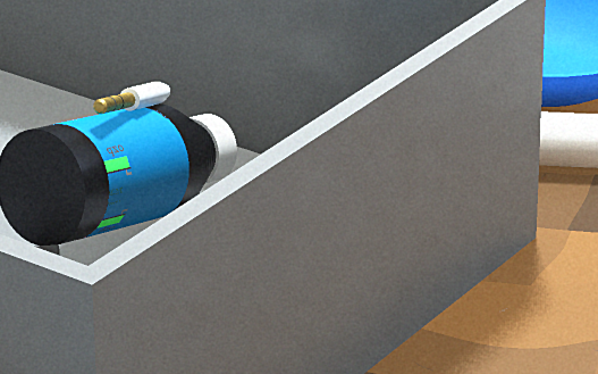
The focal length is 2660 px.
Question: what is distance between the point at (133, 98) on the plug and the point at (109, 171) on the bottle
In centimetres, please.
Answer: 4.3

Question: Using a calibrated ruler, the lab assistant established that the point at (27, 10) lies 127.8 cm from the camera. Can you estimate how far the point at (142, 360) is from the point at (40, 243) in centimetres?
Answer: 18.5

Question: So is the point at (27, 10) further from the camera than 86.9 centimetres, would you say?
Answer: yes

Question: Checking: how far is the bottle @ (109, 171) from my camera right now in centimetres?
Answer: 109.4

